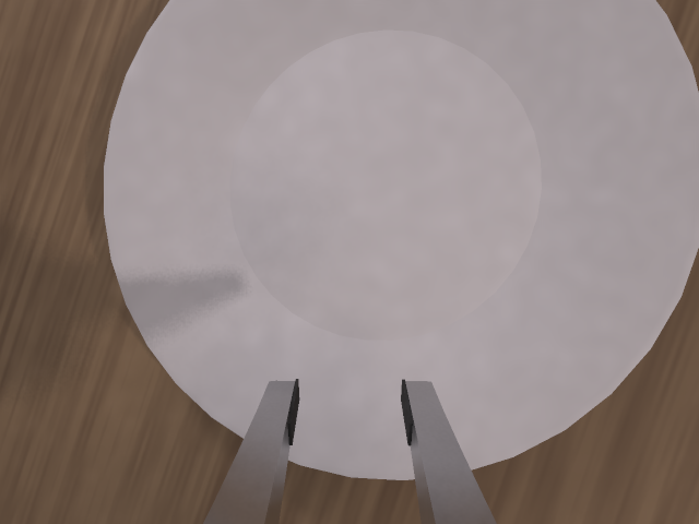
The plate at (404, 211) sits 199 mm from the camera.
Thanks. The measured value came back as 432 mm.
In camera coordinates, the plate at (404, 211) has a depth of 432 mm.
